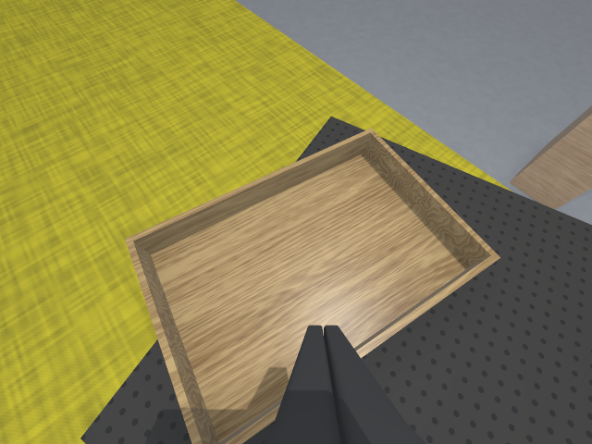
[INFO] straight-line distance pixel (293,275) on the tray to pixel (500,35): 111.6 inches
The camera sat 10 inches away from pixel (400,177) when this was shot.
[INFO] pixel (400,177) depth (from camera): 10 inches
